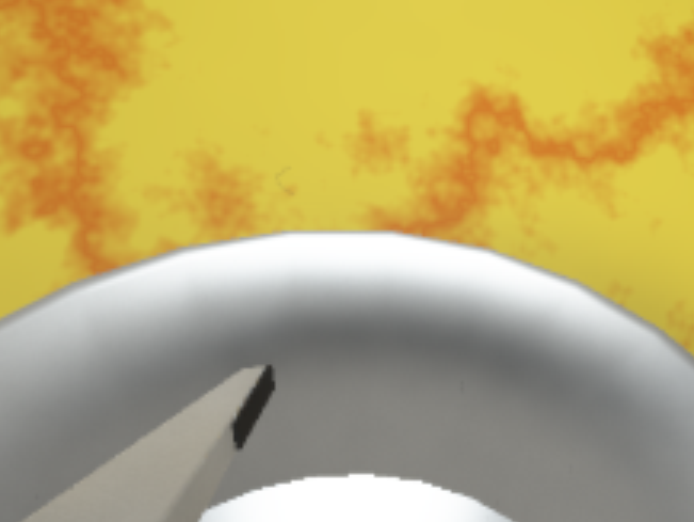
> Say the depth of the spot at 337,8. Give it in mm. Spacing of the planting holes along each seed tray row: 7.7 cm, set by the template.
Maybe 216 millimetres.
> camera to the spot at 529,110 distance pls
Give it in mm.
Depth: 210 millimetres.
